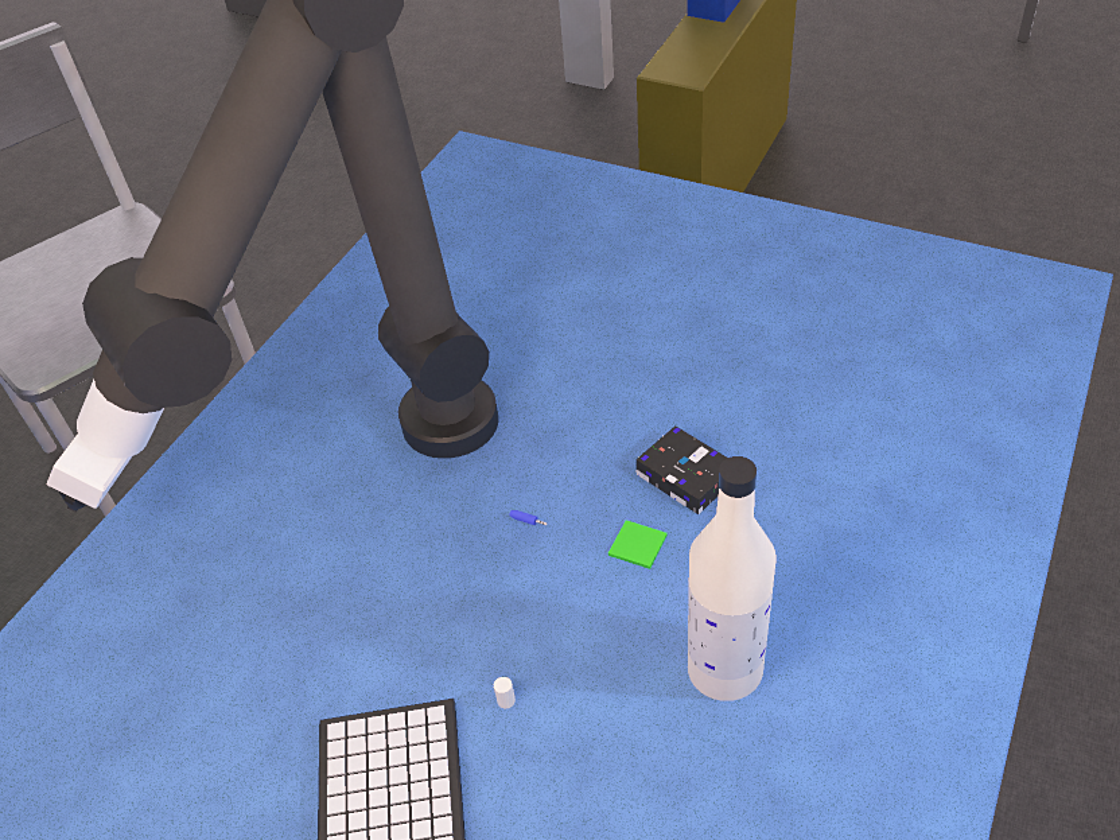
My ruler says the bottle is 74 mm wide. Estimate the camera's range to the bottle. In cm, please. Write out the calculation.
True span = 7.4 cm (as stated)
Edge pixels: (690, 577), (773, 580)
Span in pixels = √((773 - 690)² + (580 - 577)²) = 83 px
Focal length ≈ 1120 px
Depth = focal length × true span / span in pixels = 1120 × 7.4 / 83 = 99.9 cm
